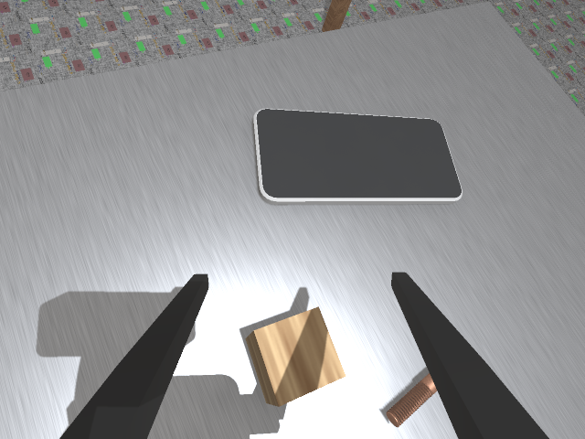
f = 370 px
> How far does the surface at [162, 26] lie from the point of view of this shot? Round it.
1.51 m
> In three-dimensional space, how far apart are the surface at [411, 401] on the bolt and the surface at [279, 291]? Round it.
0.1 m
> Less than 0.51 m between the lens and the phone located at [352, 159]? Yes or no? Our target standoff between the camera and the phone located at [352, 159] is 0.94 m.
yes
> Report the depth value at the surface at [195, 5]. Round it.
1.6 m
